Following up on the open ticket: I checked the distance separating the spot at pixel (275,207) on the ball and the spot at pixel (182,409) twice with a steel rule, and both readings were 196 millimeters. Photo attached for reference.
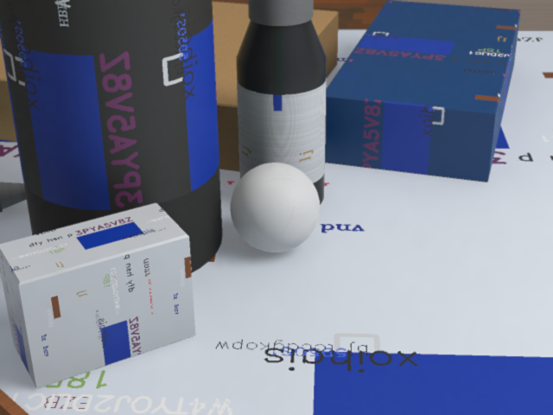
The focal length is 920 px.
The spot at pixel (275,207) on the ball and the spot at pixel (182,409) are 196 millimeters apart.
